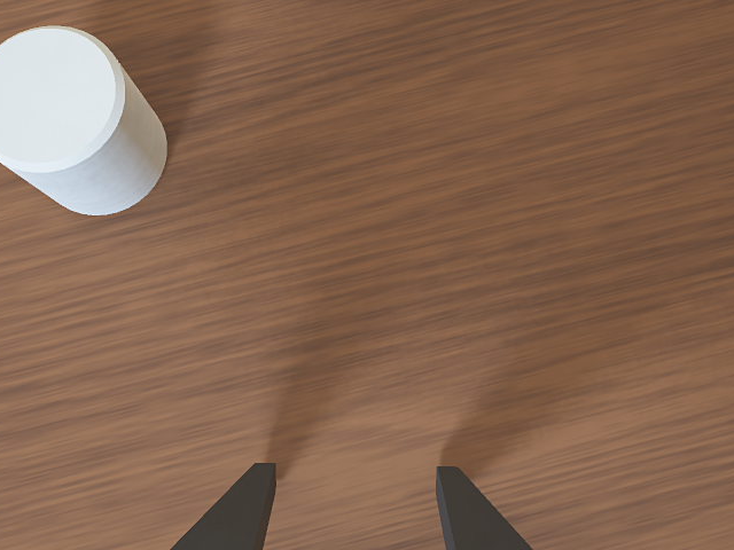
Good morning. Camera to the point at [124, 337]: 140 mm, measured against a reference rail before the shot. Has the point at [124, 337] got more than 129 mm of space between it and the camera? Yes
